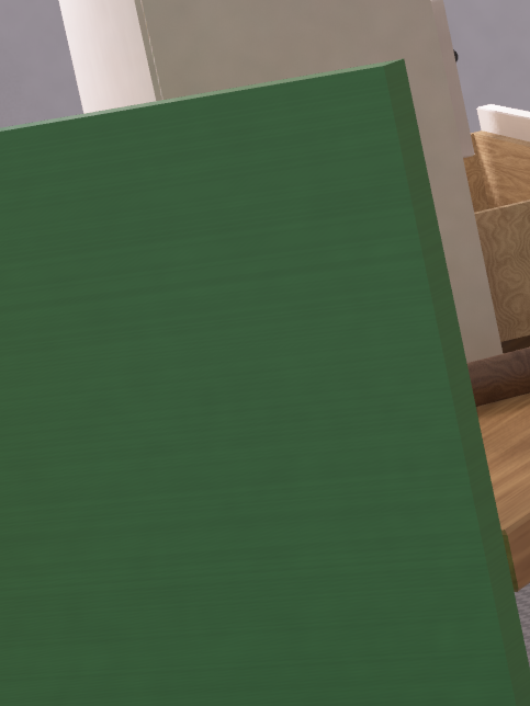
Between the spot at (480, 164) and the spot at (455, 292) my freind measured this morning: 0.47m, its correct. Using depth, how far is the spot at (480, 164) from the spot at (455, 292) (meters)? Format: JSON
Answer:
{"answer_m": 0.47}
